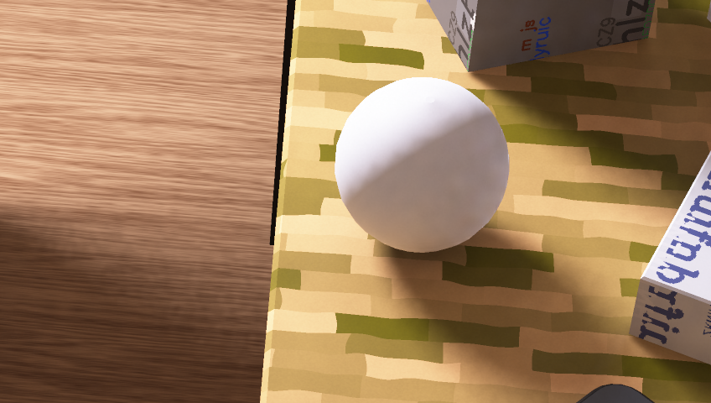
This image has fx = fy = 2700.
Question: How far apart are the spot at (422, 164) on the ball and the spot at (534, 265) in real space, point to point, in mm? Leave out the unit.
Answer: 64

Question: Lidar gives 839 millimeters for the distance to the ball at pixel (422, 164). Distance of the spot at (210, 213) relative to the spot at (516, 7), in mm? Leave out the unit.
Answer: 910

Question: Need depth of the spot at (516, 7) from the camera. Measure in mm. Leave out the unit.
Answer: 930

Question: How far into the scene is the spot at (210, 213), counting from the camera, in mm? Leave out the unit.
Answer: 1824

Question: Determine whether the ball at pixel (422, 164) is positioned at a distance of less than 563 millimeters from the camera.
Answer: no

